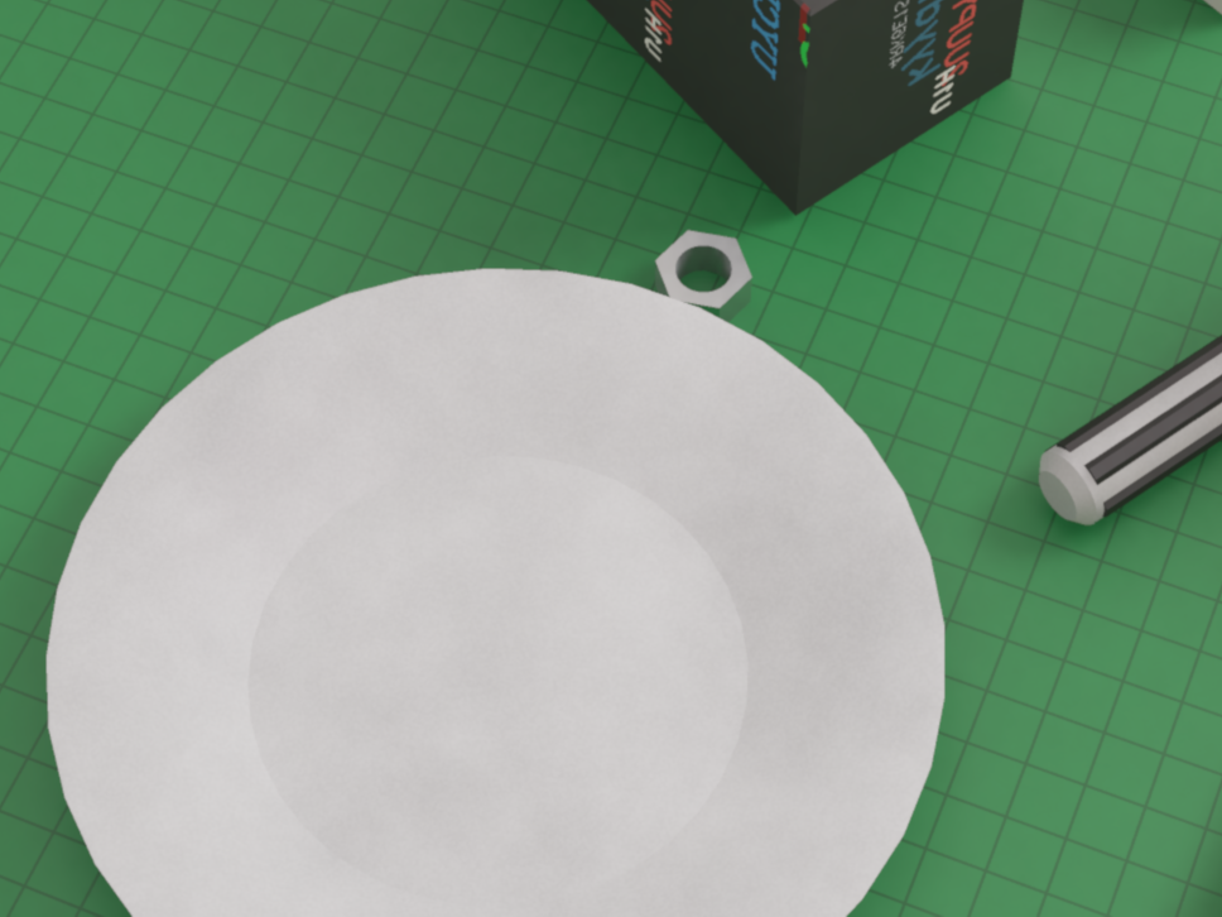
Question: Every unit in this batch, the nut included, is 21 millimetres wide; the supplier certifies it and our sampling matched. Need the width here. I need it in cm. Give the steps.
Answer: Physical span ≈ 2.1 cm (given)
So the width is 2.1 cm.
